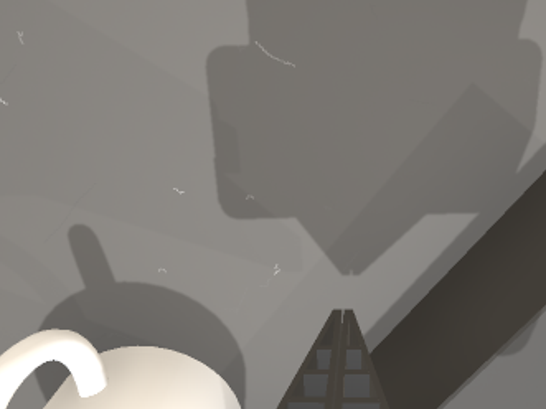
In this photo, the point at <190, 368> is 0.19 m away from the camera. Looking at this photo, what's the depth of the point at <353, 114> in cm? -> 14.6 cm
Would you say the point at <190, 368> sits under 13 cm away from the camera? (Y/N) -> N
